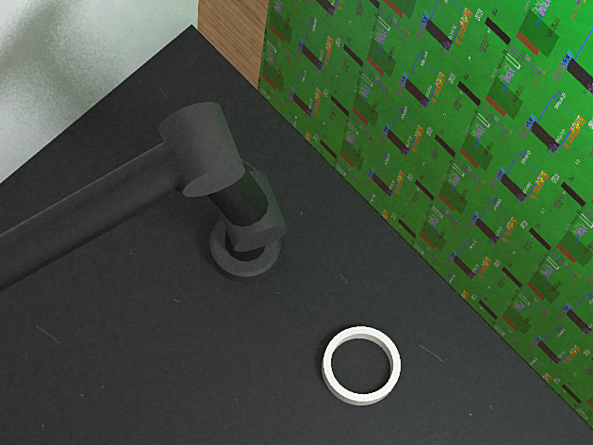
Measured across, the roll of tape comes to 9 centimeters.
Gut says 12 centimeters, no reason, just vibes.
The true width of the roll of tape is 9 centimeters.
